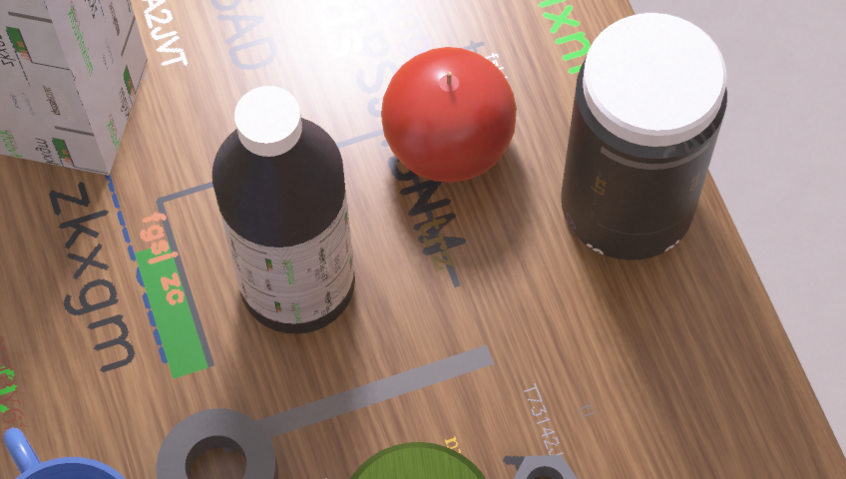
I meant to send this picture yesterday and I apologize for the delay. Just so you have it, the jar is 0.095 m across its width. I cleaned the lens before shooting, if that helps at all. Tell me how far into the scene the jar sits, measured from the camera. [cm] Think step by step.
True span: about 9.5 cm (from the question)
Endpoints: (572, 116), (711, 156)
Span in pixels = sqrt((711 - 572)^2 + (156 - 116)^2) = 145 px
Focal length: about 1750 px
Depth = focal length * true span / span in pixels = 1750 * 9.5 / 145 = 114.7 cm
